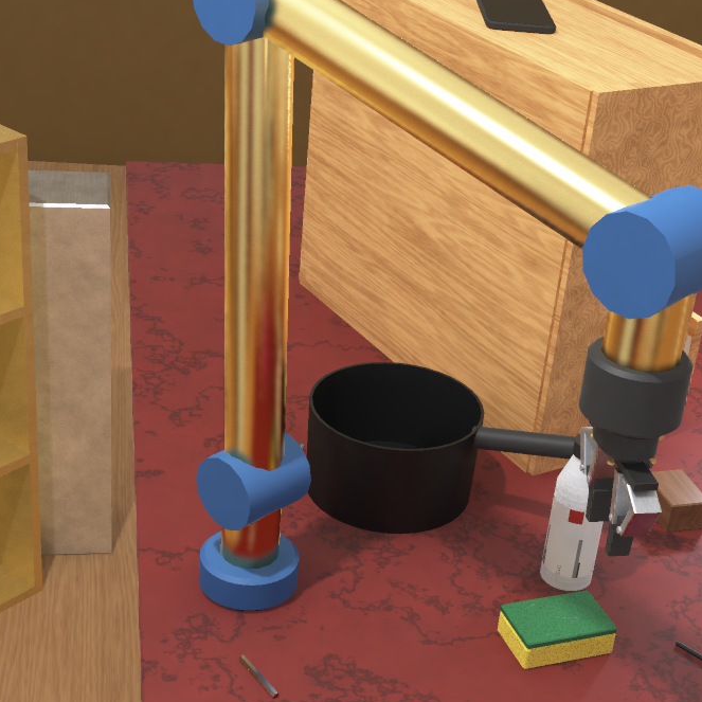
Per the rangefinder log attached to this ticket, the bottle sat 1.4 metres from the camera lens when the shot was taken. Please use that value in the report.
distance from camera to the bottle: 1.4 metres
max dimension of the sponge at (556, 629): 0.1 metres
